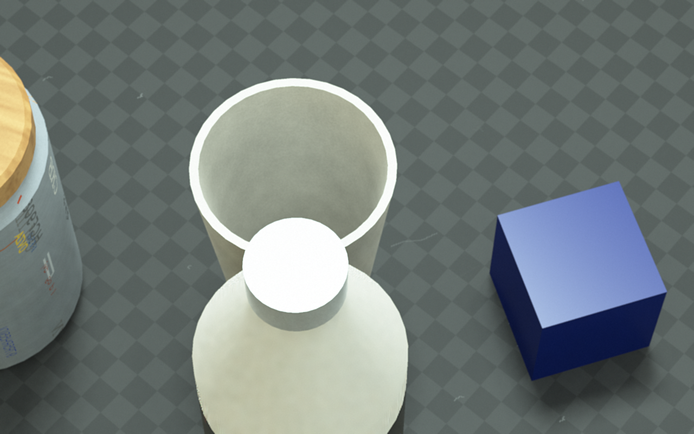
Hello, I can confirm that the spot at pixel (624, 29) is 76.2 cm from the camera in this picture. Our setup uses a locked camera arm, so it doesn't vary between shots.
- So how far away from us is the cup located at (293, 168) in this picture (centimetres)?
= 67.9
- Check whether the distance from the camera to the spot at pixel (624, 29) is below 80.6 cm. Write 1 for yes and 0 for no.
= 1
